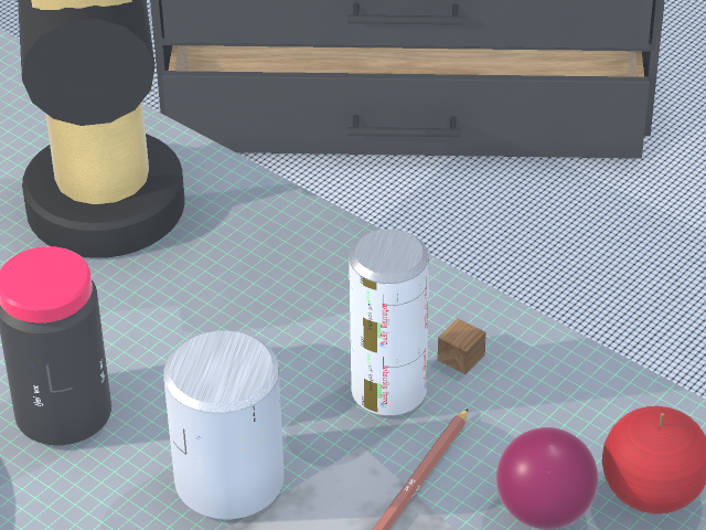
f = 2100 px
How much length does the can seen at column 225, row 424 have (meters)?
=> 0.13 m
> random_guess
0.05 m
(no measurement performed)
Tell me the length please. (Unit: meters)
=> 0.13 m
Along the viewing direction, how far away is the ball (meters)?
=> 1.34 m
